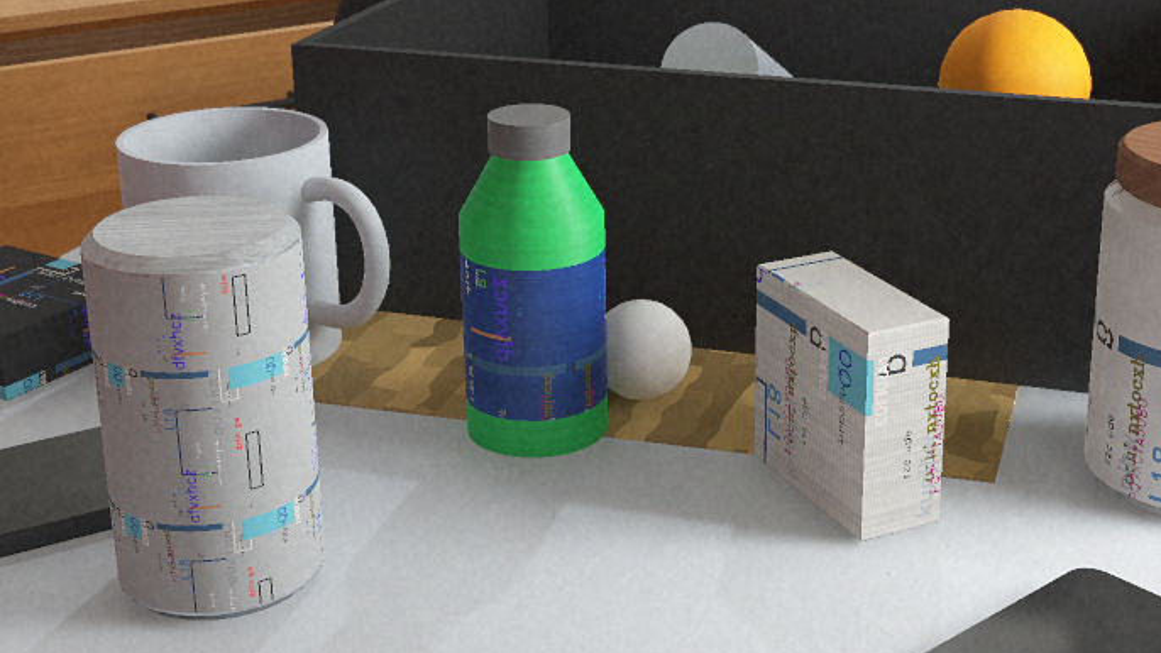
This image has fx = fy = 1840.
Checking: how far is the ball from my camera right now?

71.3 cm

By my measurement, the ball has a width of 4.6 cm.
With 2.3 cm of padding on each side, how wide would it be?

9.2 cm

